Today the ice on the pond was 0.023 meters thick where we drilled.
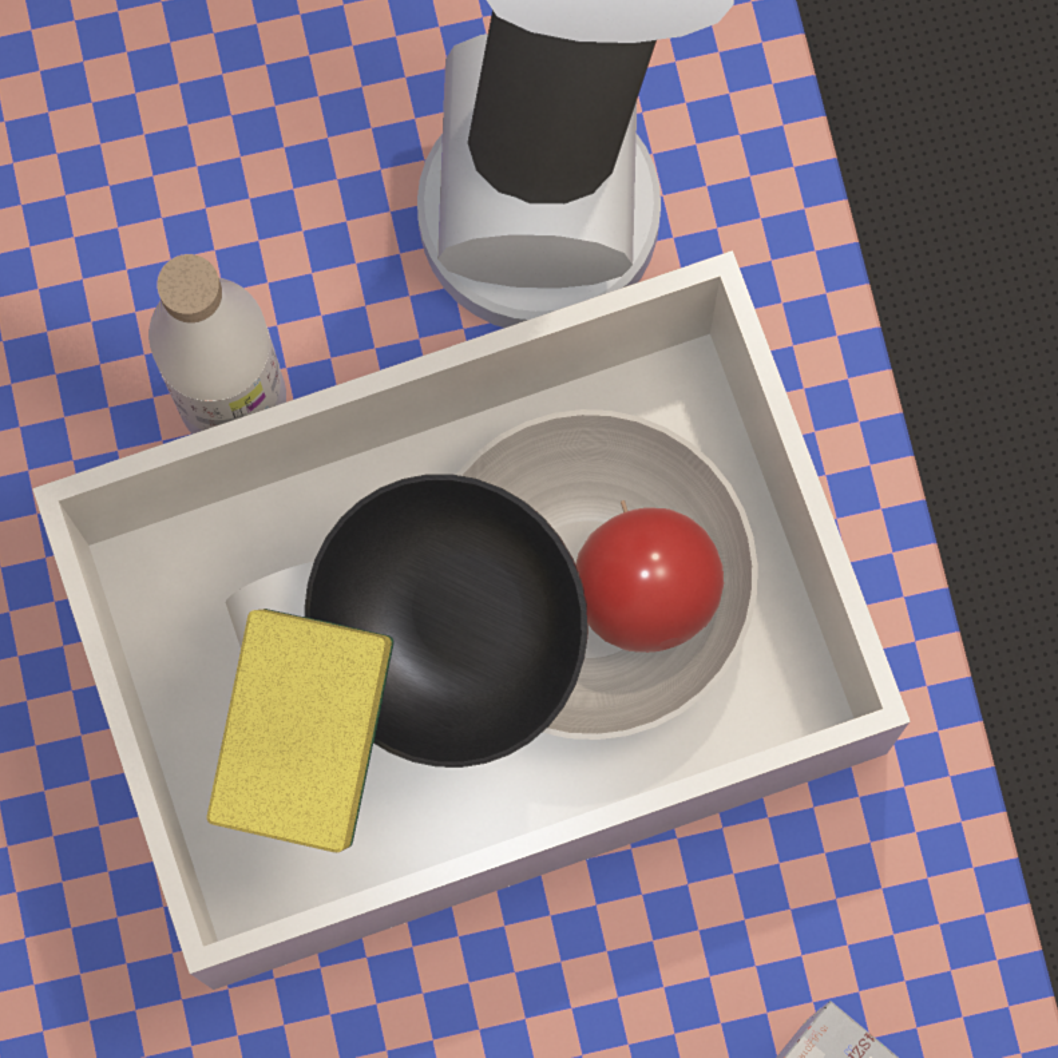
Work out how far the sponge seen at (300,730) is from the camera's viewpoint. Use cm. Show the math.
Real size ≈ 11.2 cm
Opposite edges: (277, 839), (322, 620)
Size in pixels = √((322 - 277)² + (839 - 620)²) = 224 px
Focal length ≈ 3380 px
Depth = focal length × real size / size in pixels = 3380 × 11.2 / 224 = 169.0 cm
